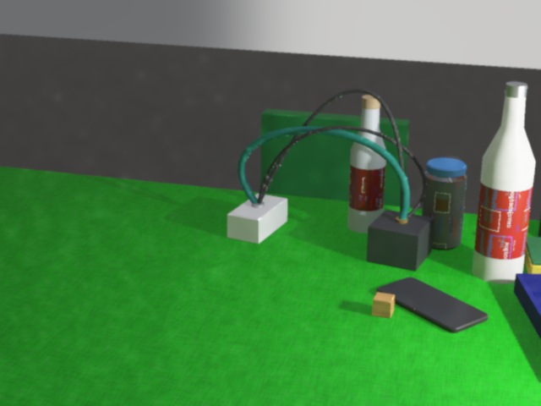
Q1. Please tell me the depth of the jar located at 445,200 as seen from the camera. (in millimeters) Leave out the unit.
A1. 1547

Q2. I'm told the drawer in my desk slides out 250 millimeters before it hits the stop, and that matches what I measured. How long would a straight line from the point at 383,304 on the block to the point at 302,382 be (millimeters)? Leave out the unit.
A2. 213

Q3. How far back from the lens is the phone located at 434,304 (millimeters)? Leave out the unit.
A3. 1381

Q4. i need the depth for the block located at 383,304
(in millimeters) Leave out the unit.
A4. 1353

